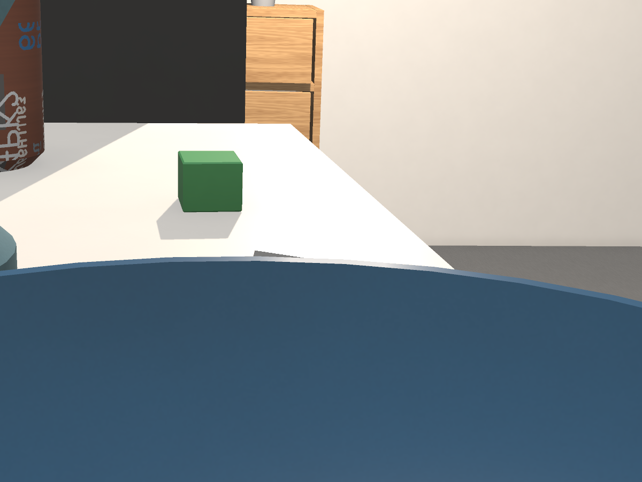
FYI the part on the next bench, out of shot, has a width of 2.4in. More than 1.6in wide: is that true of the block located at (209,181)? No.
